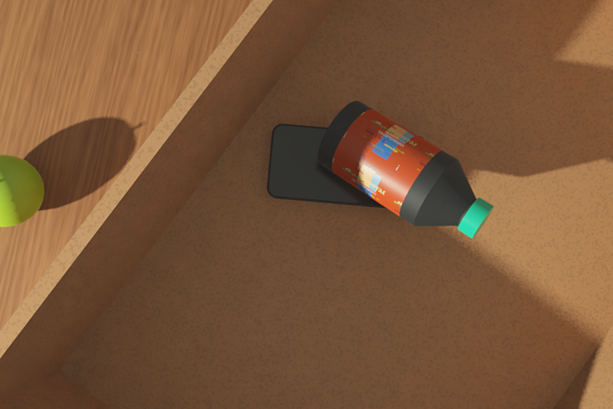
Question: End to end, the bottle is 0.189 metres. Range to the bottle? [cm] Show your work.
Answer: Actual span = 18.9 cm (your figure)
Endpoints: (331, 124), (483, 223)
Span in pixels = sqrt((483 - 331)^2 + (223 - 124)^2) = 181 px
Focal length: about 560 px
Depth = focal length * actual span / span in pixels = 560 * 18.9 / 181 = 58.5 cm
